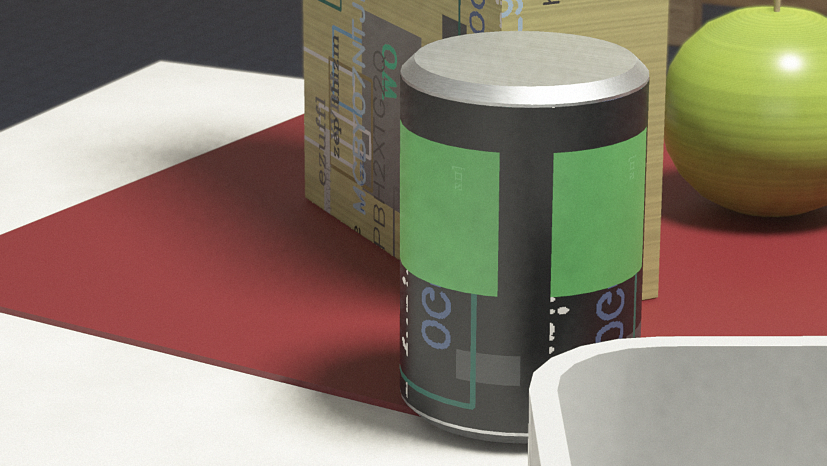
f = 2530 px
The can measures 73 mm across.
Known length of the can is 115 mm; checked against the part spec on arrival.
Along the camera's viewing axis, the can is 662 mm out.
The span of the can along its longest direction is 115 mm.
